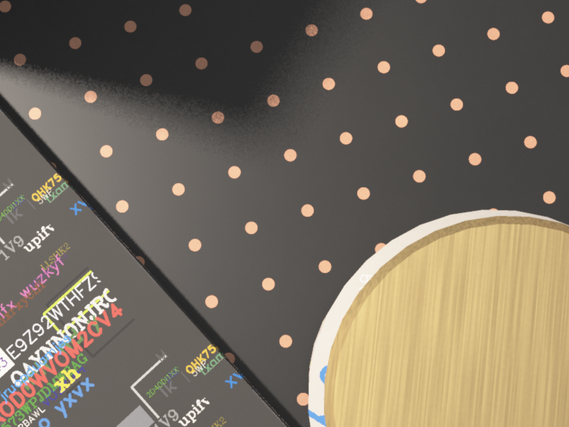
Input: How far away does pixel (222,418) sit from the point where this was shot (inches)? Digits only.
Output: 13.4
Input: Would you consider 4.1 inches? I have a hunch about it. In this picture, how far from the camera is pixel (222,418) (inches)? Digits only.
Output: 13.4
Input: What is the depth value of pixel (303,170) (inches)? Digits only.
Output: 14.1
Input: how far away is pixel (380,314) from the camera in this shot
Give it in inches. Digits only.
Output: 9.1
